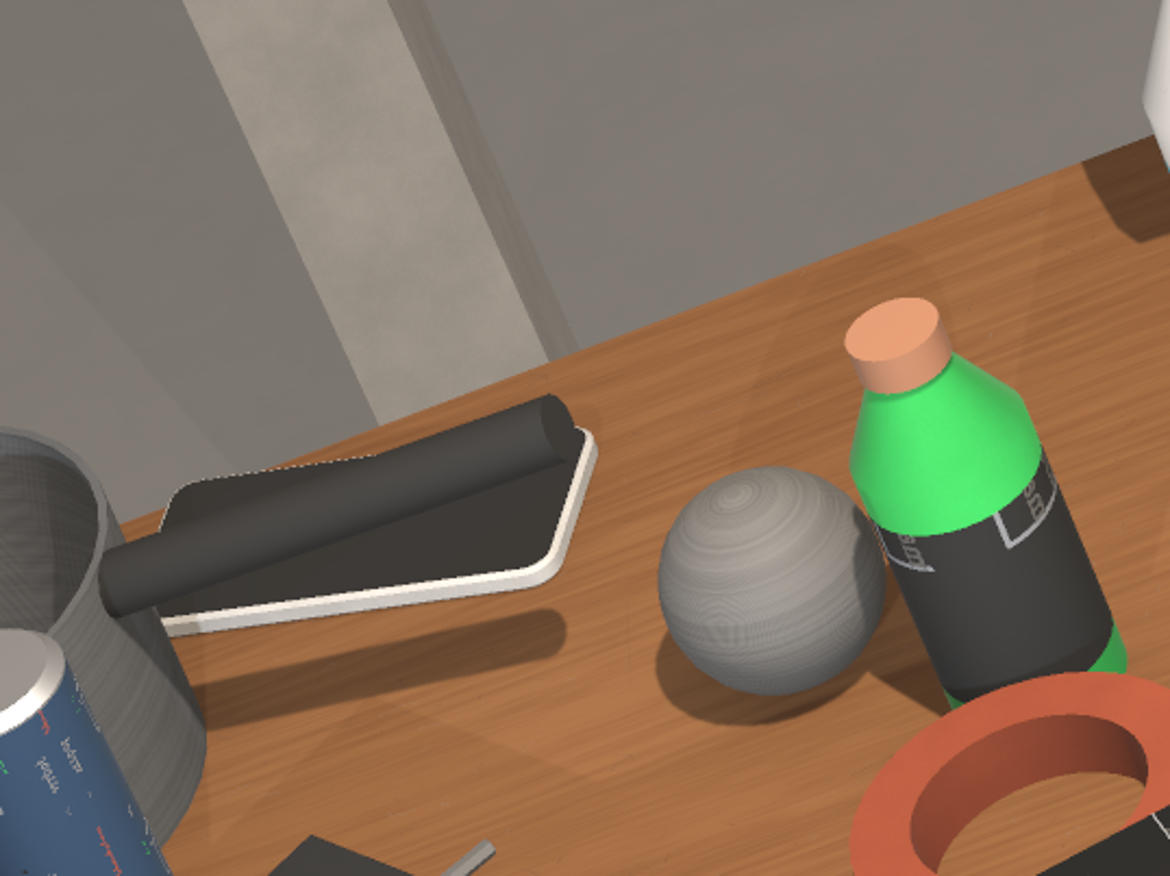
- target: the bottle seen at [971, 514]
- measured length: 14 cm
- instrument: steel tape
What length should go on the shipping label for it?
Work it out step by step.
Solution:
Real span = 14.0 cm (as stated)
So the length is 14.0 cm.
